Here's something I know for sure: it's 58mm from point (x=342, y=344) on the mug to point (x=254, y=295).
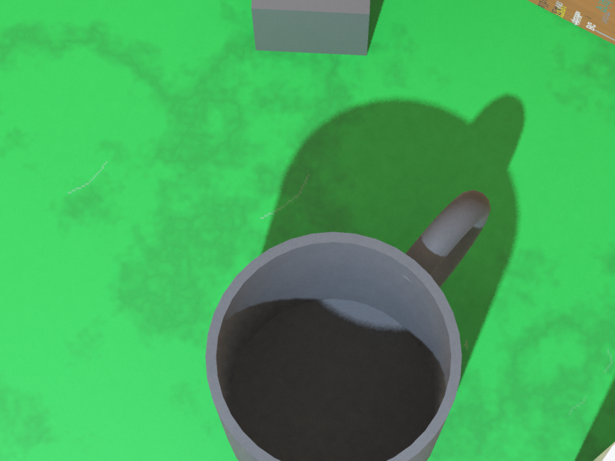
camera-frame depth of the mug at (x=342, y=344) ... 589mm.
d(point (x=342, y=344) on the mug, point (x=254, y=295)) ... 58mm.
